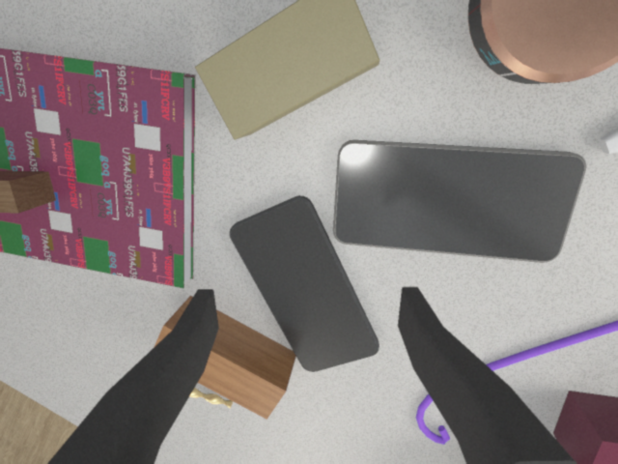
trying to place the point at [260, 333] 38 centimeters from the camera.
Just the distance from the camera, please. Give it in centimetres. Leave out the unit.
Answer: 31
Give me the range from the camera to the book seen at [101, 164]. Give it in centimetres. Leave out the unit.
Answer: 26
